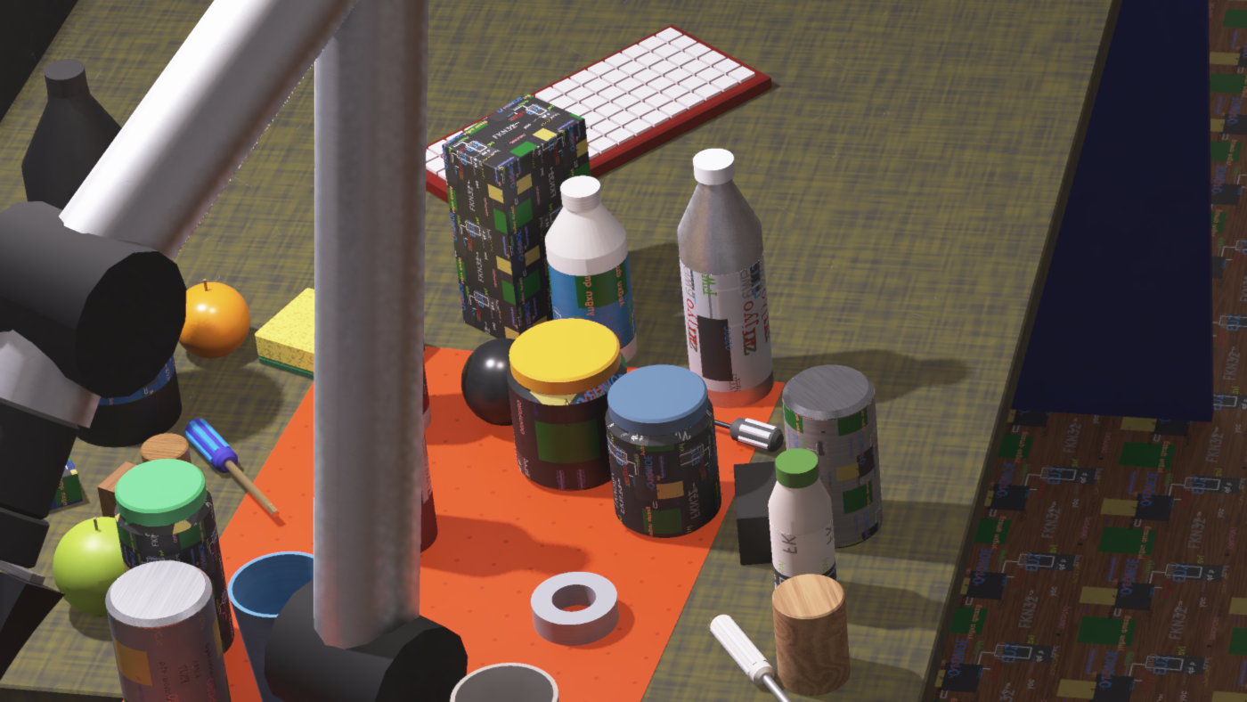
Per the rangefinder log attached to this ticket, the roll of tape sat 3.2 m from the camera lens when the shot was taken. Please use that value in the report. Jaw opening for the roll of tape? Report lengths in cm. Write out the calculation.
Distance ≈ 320.0 cm (as stated)
Edges: (533, 613), (618, 604)
Apparent size = √((618 − 533)² + (613 − 604)²) = 85 px
Focal length ≈ 4520 px
Physical size = distance × apparent size / focal length = 320.0 × 85 / 4520 = 6.0 cm
